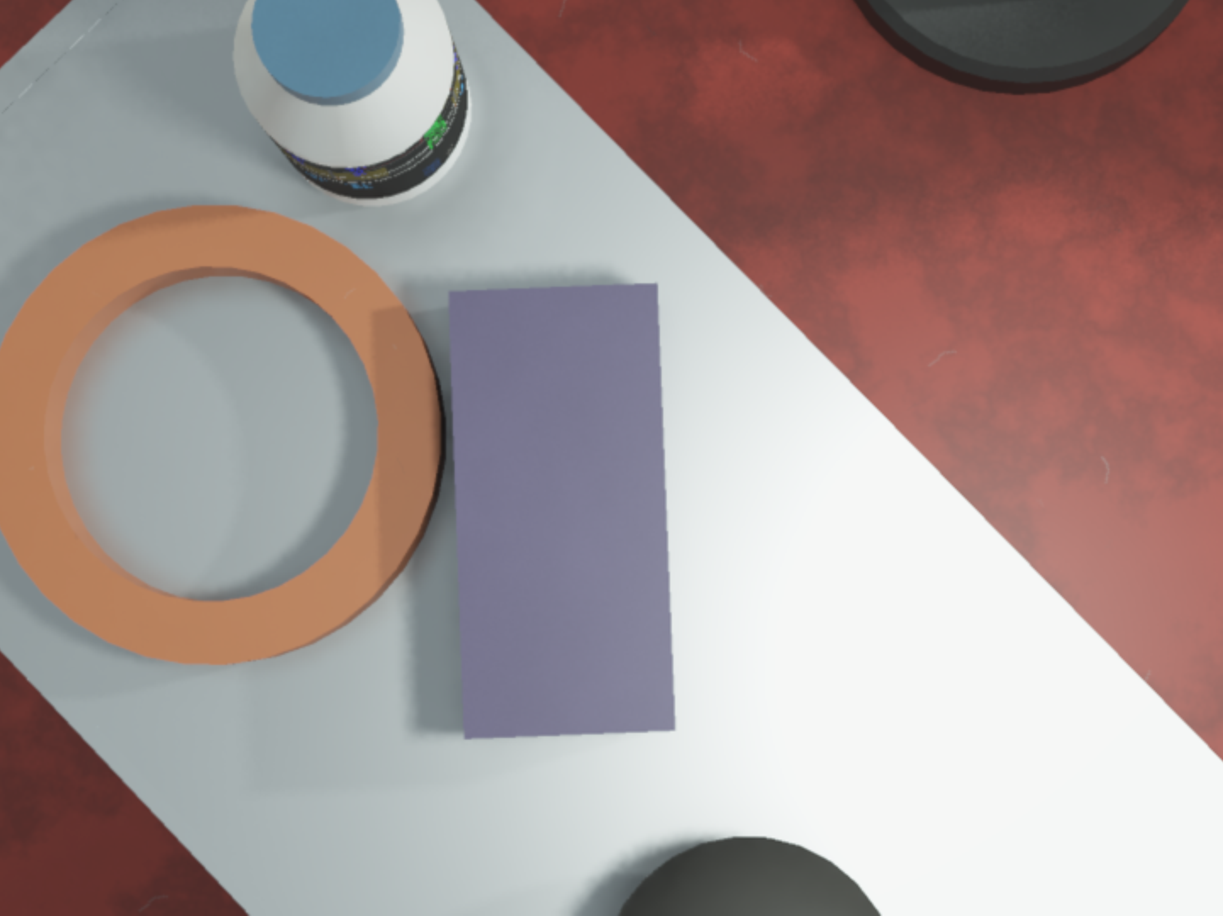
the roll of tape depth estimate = 83.9cm
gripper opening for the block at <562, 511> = 4.6cm
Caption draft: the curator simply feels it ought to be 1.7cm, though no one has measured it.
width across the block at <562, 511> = 4.6cm
